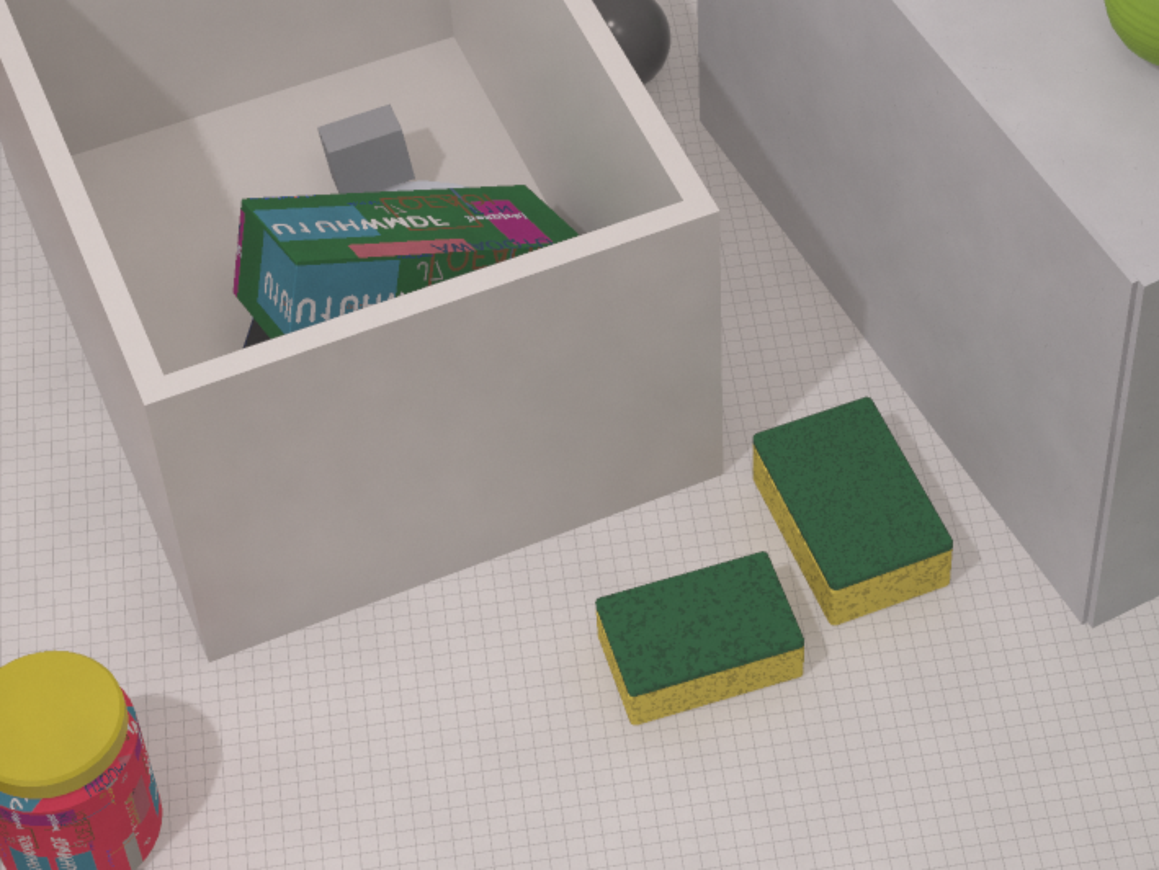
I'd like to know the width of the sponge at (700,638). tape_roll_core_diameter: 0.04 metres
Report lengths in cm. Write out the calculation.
Depth ≈ 156.6 cm
Endpoints: (682, 574), (719, 700)
Size in pixels = √((719 − 682)² + (700 − 574)²) = 131 px
Focal length ≈ 2970 px
Actual size = depth × size in pixels / focal length = 156.6 × 131 / 2970 = 6.9 cm
